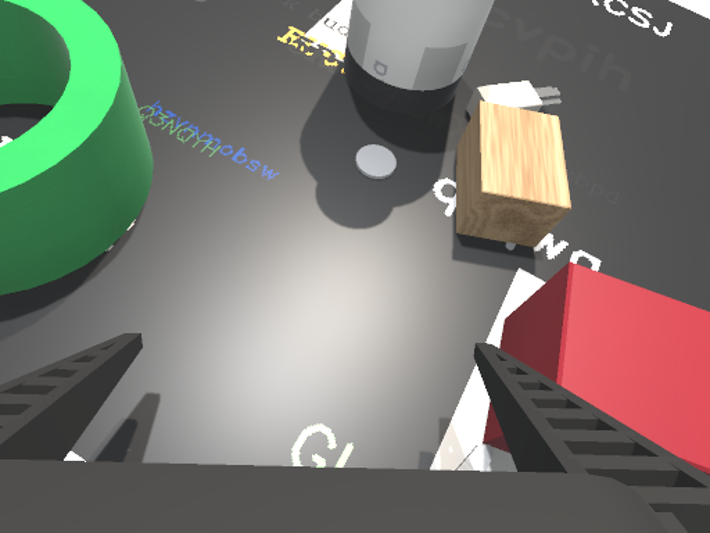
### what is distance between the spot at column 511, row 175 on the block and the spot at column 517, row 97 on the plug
6.8 cm

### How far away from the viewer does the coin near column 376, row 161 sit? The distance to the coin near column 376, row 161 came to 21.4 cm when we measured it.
21.4 cm

